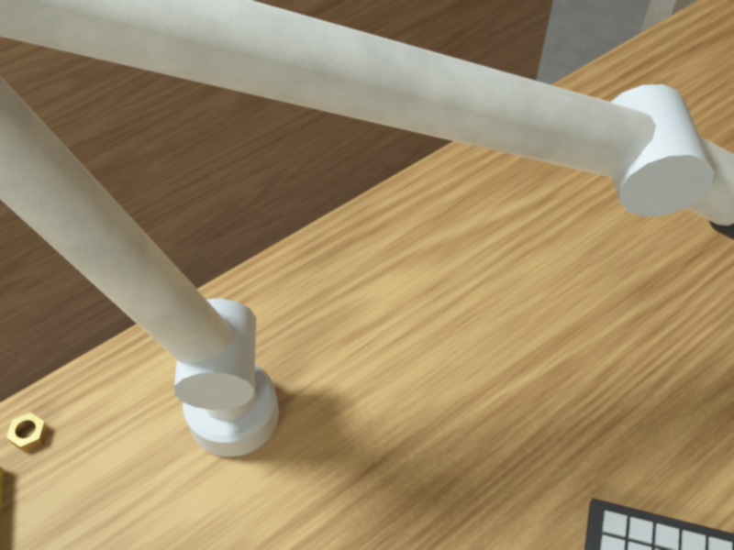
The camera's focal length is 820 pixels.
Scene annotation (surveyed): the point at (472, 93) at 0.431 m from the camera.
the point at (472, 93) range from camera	0.431 m.
